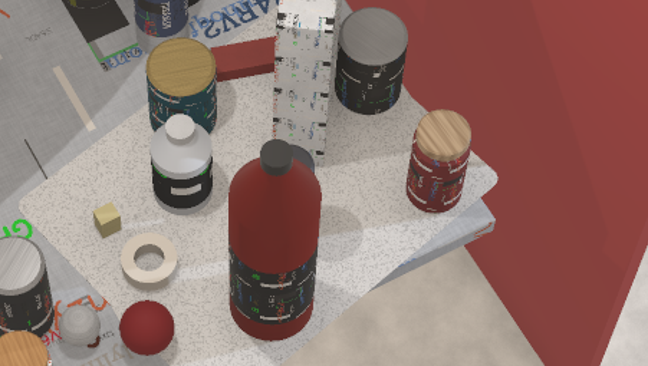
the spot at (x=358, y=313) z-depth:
2.88 m
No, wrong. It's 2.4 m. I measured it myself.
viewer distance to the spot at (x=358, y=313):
2.4 m
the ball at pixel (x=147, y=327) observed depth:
1.63 m
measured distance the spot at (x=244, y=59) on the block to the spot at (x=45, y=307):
0.32 m
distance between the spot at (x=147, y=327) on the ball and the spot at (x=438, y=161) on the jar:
0.29 m
